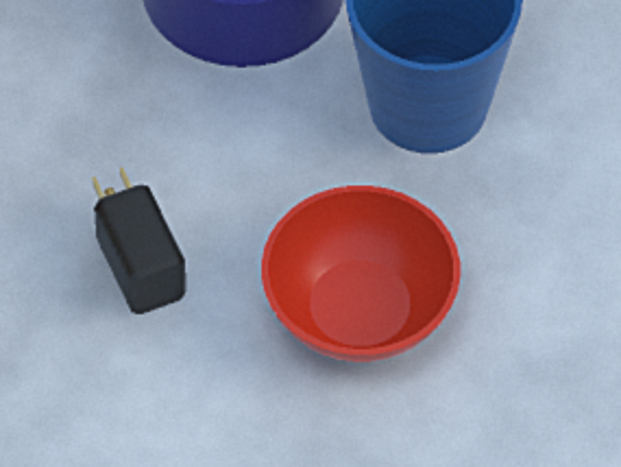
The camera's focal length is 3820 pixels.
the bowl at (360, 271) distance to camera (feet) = 5.4
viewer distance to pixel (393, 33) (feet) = 5.6
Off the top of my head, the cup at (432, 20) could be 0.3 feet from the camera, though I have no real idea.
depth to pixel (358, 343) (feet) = 5.4
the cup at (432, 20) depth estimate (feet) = 5.6
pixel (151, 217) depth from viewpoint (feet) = 5.3
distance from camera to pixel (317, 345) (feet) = 5.2
